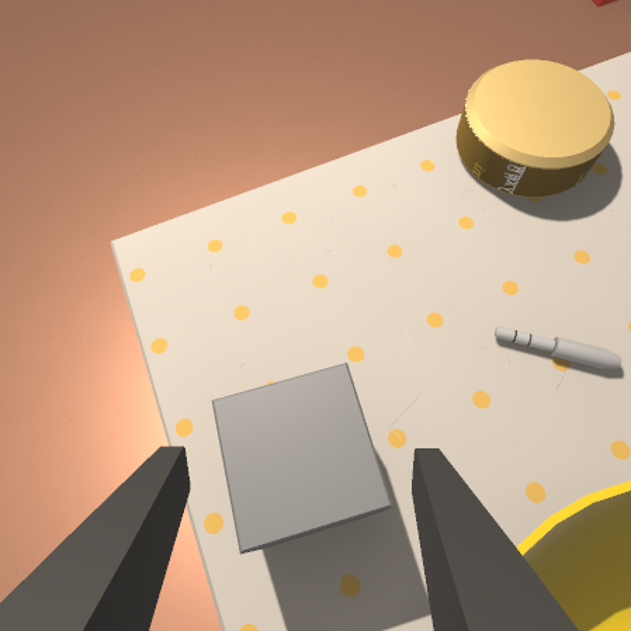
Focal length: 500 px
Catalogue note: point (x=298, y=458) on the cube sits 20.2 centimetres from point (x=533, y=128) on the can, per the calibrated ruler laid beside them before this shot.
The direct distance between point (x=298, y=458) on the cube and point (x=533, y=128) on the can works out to 20.2 centimetres.
